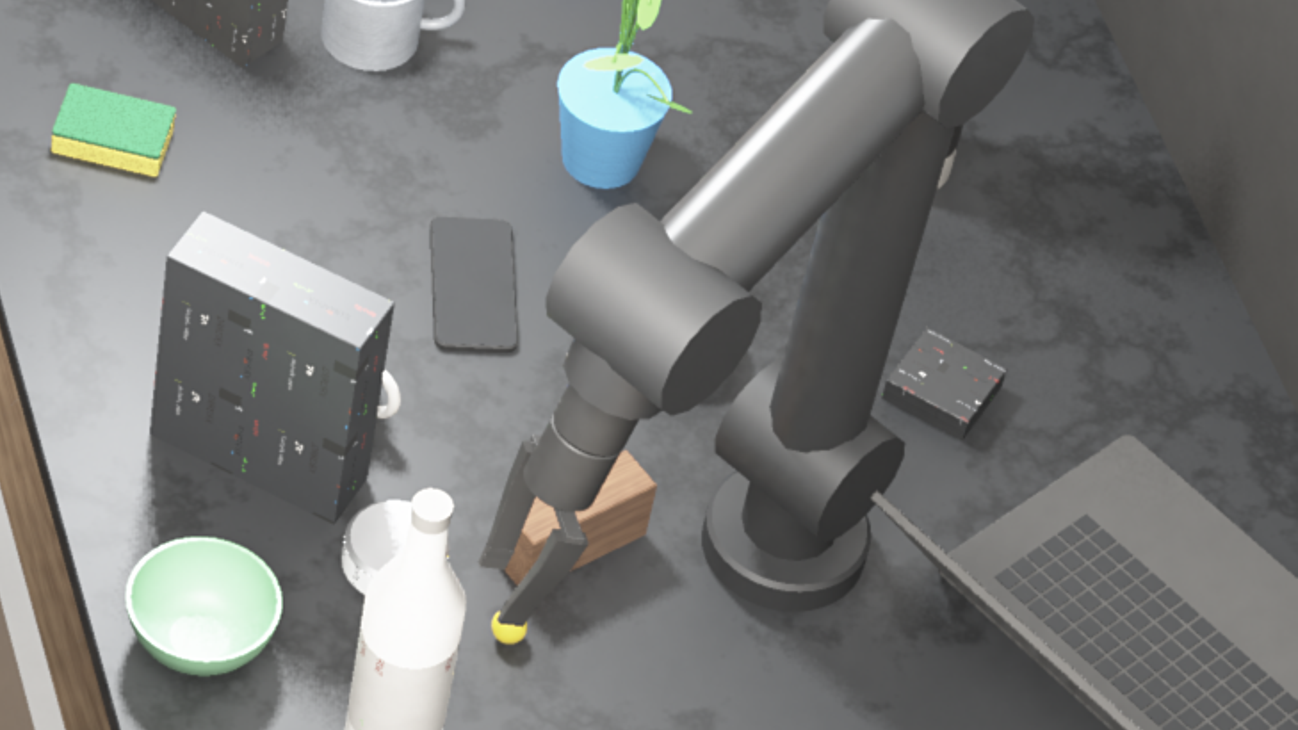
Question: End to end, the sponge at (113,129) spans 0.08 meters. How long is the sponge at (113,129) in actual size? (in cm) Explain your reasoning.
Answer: Physical size = 8.0 cm, as given
So the length is 8.0 cm.
